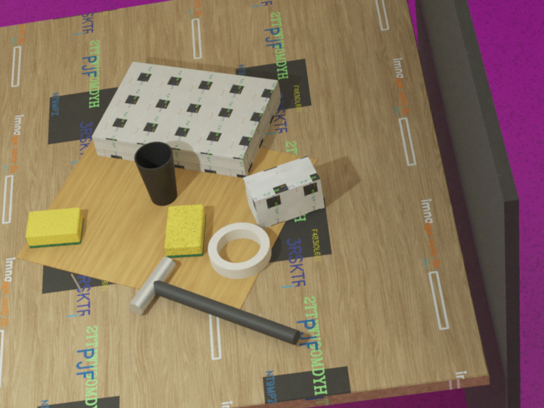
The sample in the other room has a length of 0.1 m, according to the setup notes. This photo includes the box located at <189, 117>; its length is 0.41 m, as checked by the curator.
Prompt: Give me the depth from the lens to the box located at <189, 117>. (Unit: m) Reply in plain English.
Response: The depth of the box located at <189, 117> is 3.65 m.

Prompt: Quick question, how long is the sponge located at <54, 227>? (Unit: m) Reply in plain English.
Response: The longest visible dimension of the sponge located at <54, 227> is 0.14 m.

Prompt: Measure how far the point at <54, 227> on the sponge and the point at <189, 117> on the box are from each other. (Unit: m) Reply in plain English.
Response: Taking depth into account, the point at <54, 227> on the sponge and the point at <189, 117> on the box are 0.44 m apart.

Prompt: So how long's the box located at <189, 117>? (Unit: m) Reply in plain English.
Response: Along its longest axis, the box located at <189, 117> measures 0.41 m.

